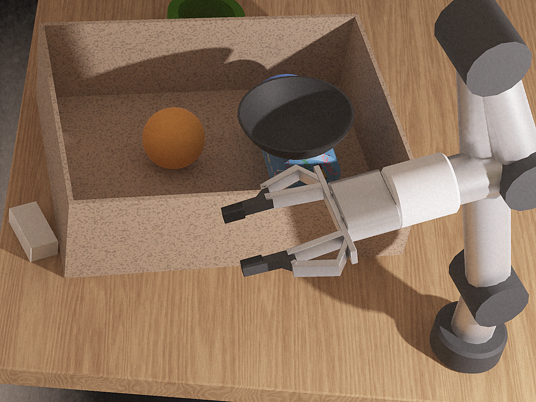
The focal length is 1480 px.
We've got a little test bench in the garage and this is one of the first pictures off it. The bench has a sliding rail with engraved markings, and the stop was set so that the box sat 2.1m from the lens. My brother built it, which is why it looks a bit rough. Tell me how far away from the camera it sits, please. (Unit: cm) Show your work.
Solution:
Distance from the camera ≈ 210.0 cm (from the question)
No estimate is needed, so the answer is 210.0 cm.
